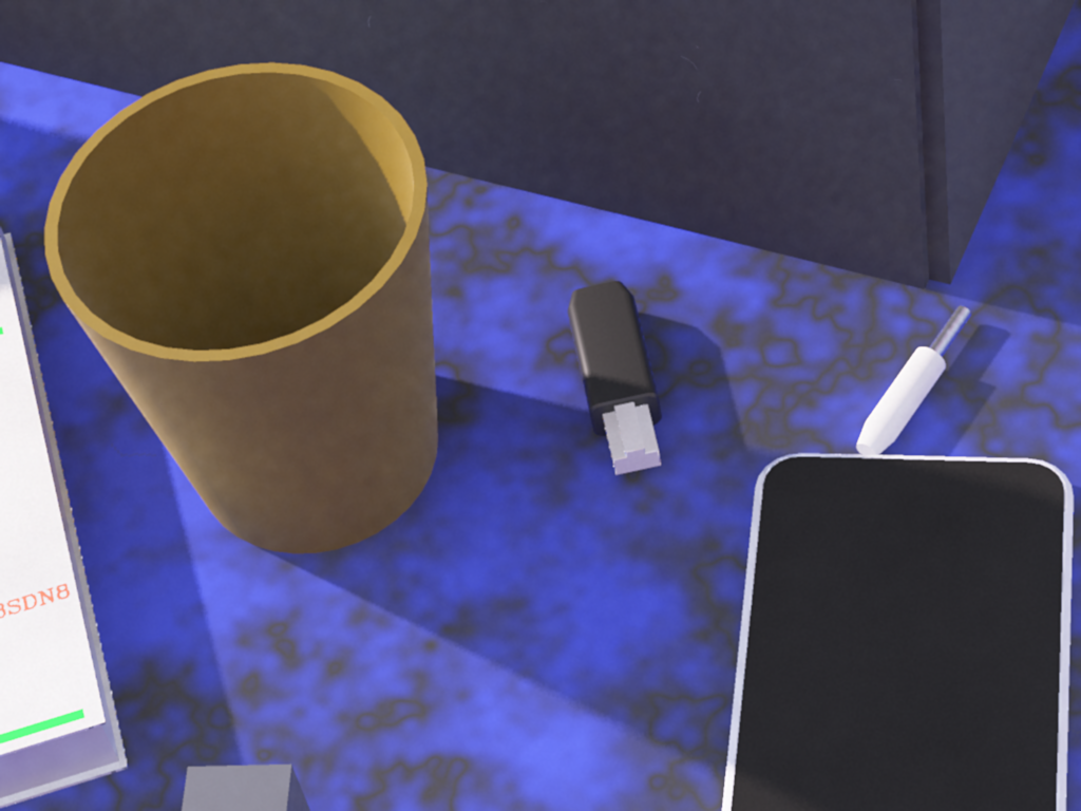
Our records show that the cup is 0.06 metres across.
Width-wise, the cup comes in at 0.06 metres.
